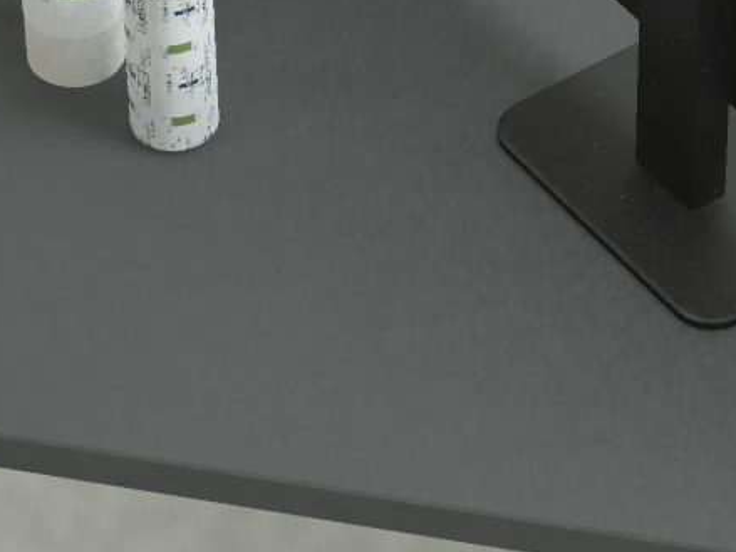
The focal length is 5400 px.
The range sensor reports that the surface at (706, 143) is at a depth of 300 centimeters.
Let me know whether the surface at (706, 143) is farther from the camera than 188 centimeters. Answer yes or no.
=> Yes
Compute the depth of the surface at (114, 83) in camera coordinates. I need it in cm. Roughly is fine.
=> 313 centimeters from the camera.
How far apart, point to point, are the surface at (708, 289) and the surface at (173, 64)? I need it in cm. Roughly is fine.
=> Straight line: 33 centimeters.
